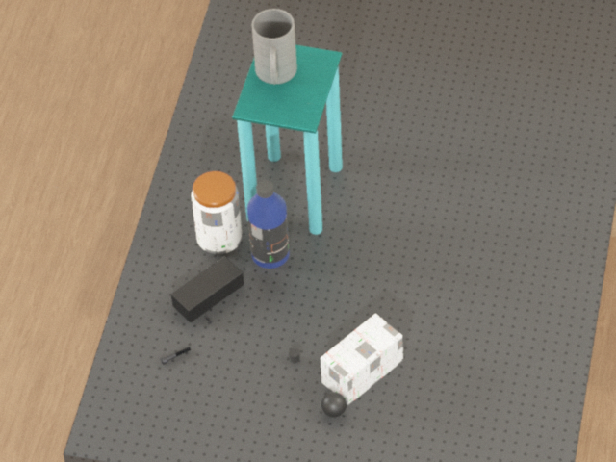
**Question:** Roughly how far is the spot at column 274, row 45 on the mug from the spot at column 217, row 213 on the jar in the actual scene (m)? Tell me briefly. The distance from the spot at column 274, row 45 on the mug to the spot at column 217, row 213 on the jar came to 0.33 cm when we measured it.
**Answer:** It looks closer to 0.33 metres, so I'd double-check that 0.33 cm.

